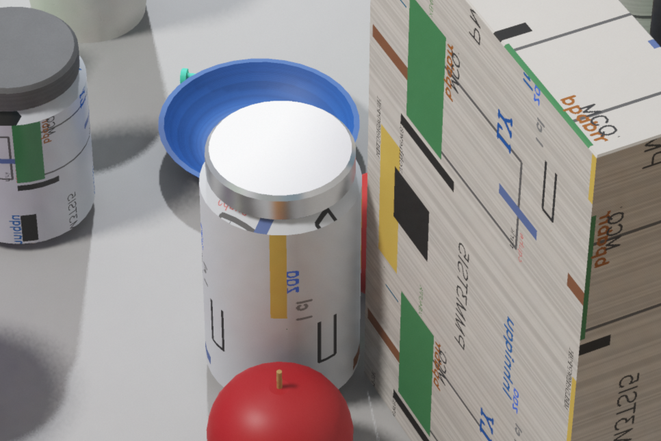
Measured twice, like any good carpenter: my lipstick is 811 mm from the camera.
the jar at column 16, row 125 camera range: 1377 mm
